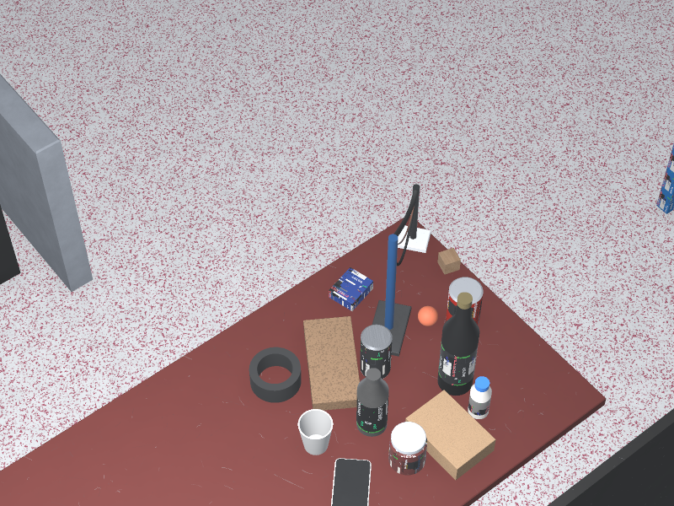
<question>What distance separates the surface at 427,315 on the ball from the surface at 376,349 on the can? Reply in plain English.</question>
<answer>Straight line: 0.2m.</answer>
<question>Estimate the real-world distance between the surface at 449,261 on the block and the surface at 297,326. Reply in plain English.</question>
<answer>My estimate is 0.37m.</answer>
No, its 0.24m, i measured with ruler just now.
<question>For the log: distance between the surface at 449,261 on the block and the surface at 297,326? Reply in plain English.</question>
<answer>Straight line: 0.24m.</answer>
